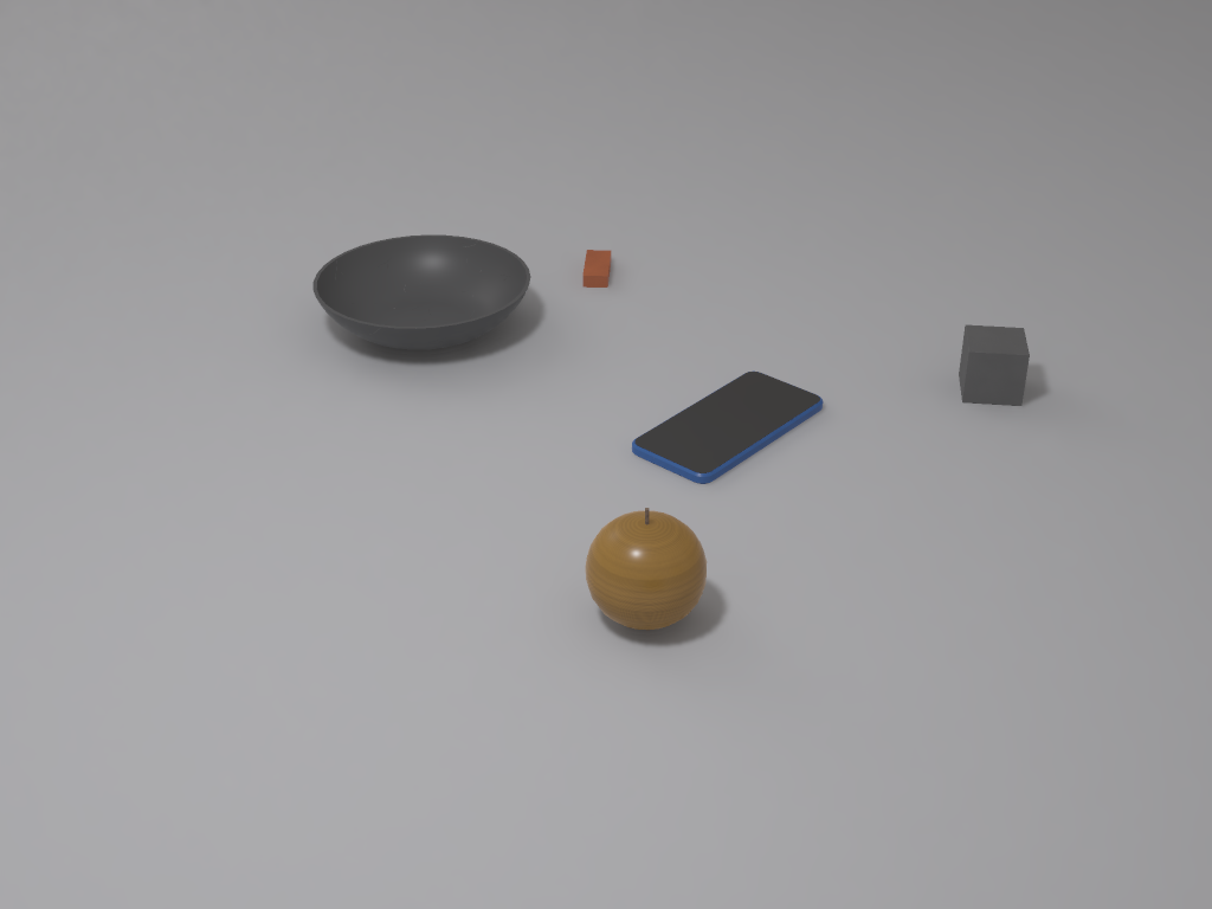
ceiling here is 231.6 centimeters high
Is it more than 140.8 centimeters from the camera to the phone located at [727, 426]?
Nope
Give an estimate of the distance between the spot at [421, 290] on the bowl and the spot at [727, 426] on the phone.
32.2 centimeters
